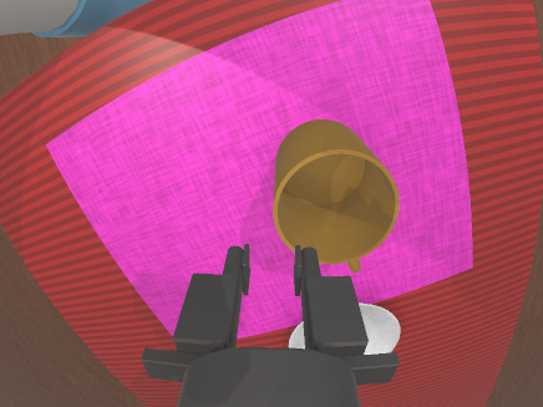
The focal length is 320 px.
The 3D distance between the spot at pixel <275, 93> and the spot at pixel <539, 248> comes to 1485 millimeters.
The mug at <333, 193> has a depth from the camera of 308 millimeters.
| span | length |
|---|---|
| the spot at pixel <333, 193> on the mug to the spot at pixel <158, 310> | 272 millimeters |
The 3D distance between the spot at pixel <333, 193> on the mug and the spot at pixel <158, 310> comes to 272 millimeters.
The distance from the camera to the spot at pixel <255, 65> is 261 millimeters.
